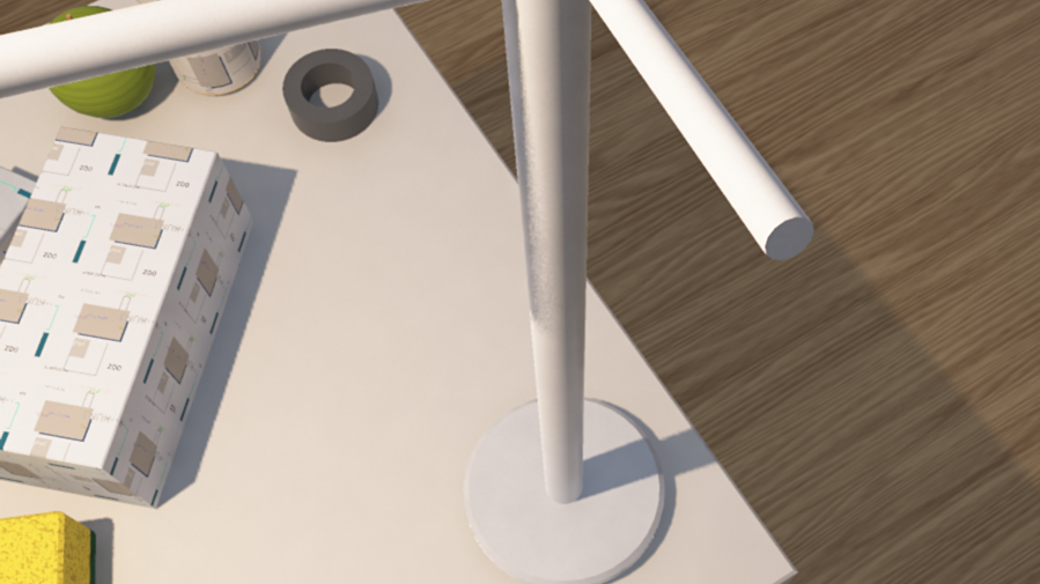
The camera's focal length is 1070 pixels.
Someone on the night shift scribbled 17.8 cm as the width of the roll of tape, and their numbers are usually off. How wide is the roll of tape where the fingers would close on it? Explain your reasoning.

Depth: about 63.3 cm
Edge pixels: (289, 109), (373, 81)
Size in the image = sqrt((373 - 289)^2 + (109 - 81)^2) = 89 px
True size = depth * size in the image / focal length = 63.3 * 89 / 1070 = 5.3 cm
